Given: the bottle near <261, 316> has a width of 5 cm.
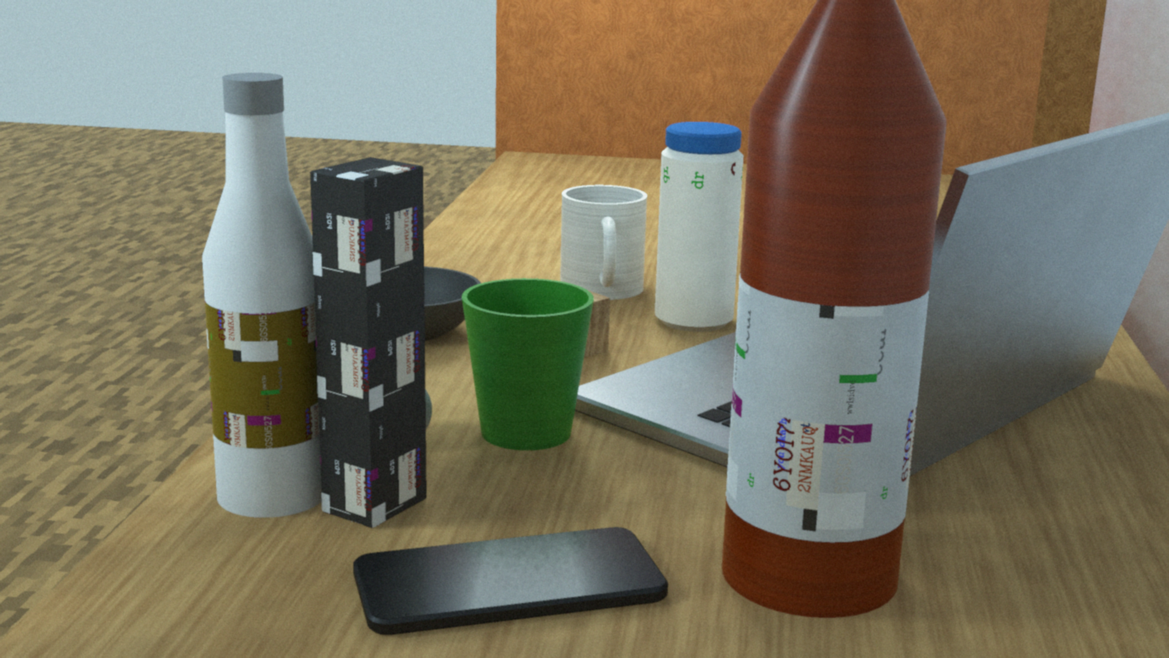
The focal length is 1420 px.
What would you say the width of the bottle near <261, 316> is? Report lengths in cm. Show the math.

Actual size = 5.0 cm (from the question)
No estimate is needed, so the answer is 5.0 cm.
